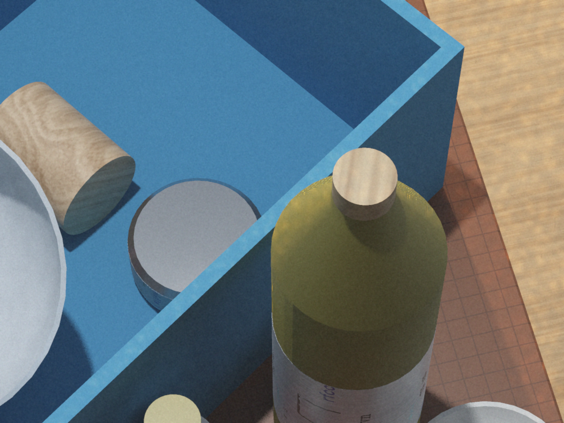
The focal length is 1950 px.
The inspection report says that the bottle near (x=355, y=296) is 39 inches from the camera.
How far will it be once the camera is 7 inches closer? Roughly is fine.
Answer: That would be 32 inches.
